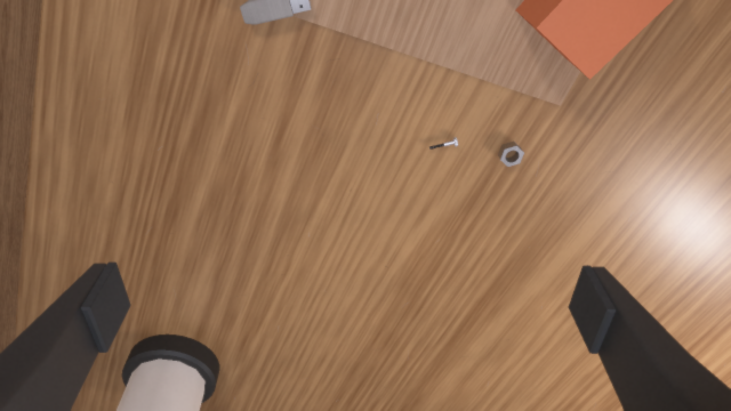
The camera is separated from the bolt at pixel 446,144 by 38.6 cm.
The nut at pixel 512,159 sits 39.6 cm from the camera.
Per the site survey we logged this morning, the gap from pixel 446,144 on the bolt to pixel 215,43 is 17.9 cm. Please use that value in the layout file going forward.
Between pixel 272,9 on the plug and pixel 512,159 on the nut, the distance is 20.8 cm.
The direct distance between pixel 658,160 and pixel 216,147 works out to 34.7 cm.
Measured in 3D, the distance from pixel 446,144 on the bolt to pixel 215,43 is 17.9 cm.
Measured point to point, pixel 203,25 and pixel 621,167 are 33.2 cm apart.
